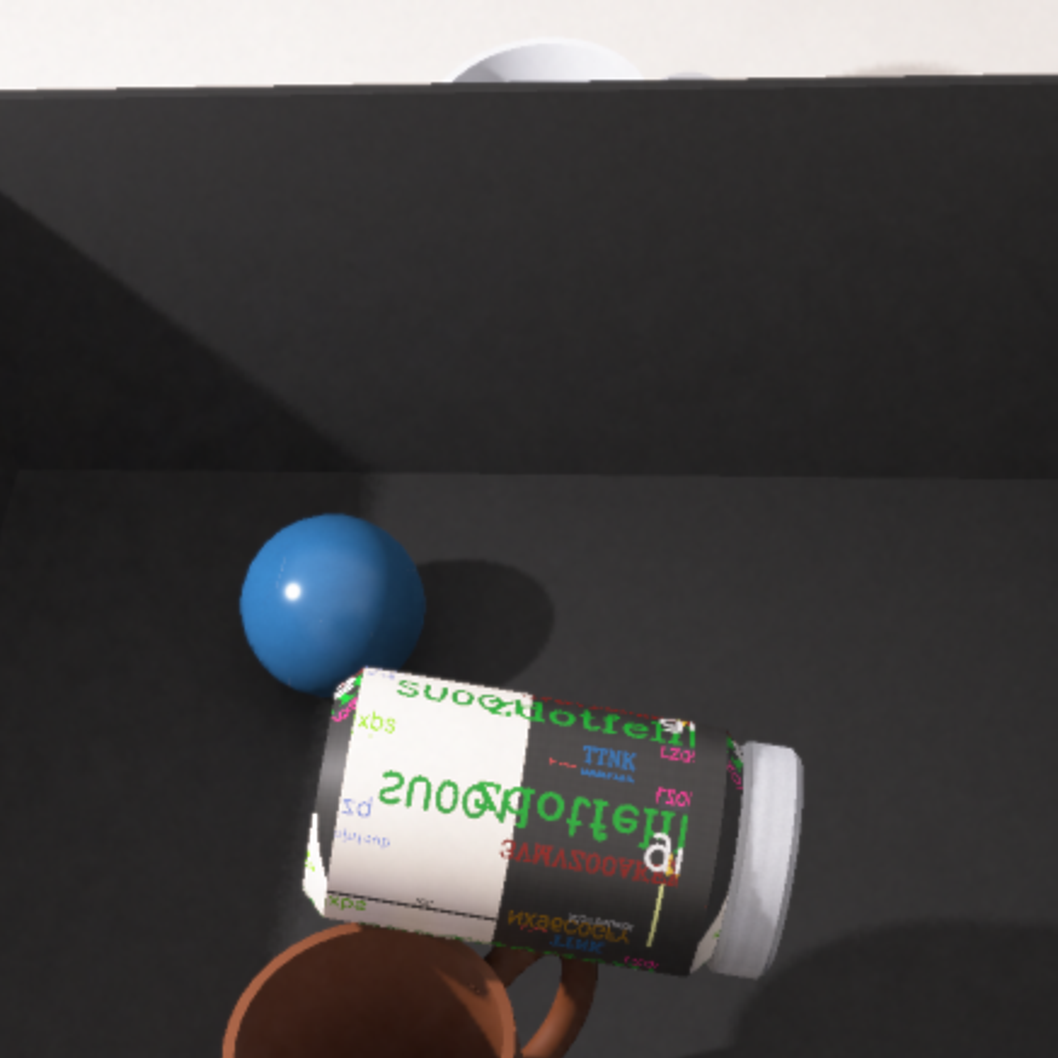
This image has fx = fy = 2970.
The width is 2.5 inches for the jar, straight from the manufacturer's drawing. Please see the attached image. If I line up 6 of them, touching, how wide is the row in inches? 15 inches
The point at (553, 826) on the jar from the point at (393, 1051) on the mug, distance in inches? approx. 4.7 inches
